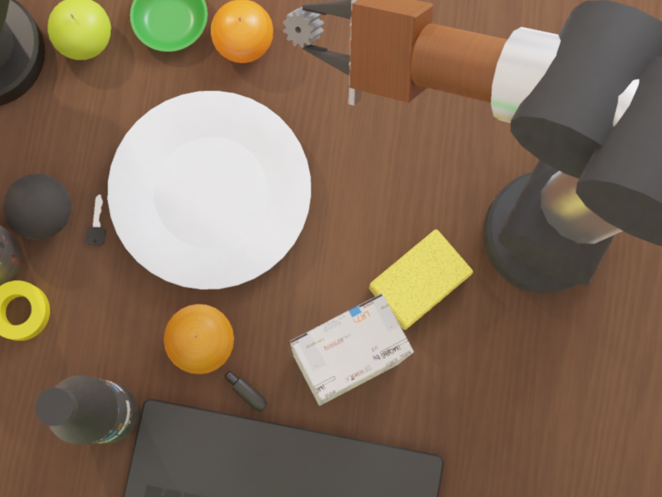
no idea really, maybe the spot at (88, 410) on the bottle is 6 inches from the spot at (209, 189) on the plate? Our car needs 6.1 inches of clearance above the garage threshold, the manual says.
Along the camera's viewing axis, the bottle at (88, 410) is 35 inches out.
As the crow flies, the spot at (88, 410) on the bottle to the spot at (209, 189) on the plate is 12 inches.
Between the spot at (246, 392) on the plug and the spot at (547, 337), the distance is 12 inches.
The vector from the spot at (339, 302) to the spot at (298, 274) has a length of 2 inches.
